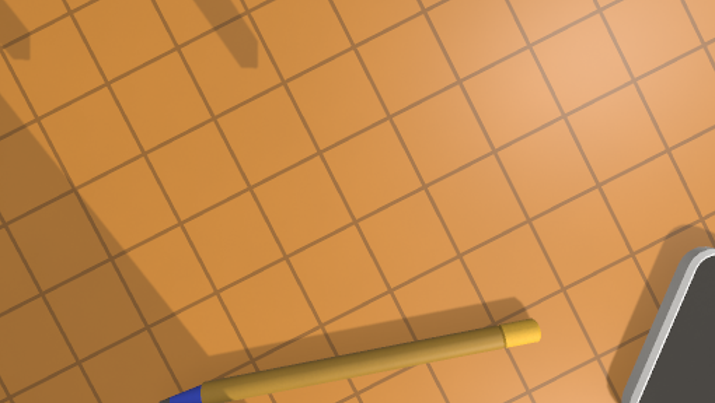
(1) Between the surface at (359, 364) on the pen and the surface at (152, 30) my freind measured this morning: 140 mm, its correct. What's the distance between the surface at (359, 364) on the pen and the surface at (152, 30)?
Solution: 140 mm
